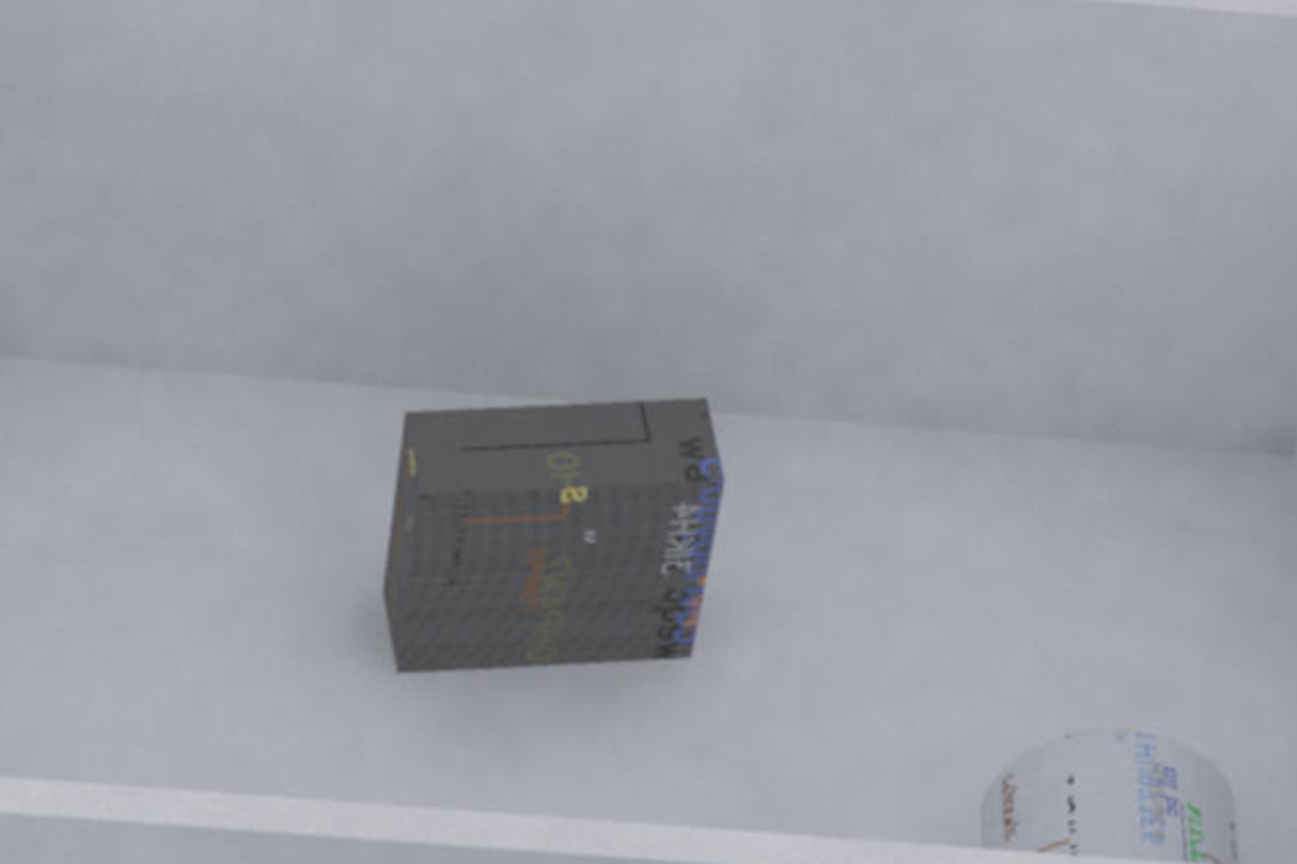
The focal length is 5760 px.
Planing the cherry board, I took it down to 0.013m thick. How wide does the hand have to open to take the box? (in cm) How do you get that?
Depth ~ 150.4 cm
Endpoints: (388, 543), (714, 528)
Span in the image = sqrt((714 - 388)**2 + (543 - 528)**2) = 326 px
Physical span = depth * span in the image / focal length = 150.4 * 326 / 5760 = 8.5 cm
